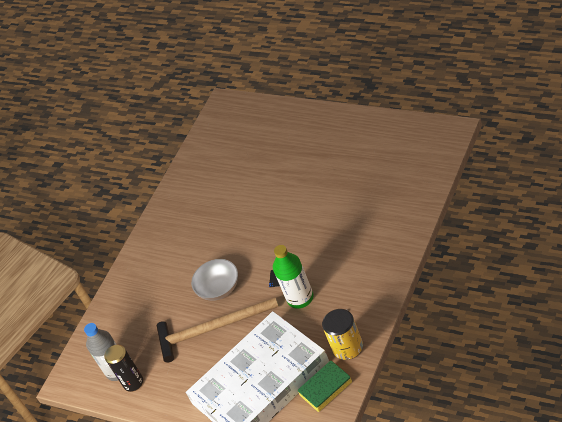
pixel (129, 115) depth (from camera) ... 5.11m
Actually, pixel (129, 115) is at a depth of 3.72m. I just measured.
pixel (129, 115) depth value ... 3.72m
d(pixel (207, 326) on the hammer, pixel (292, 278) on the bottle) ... 0.19m
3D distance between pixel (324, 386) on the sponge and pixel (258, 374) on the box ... 0.11m
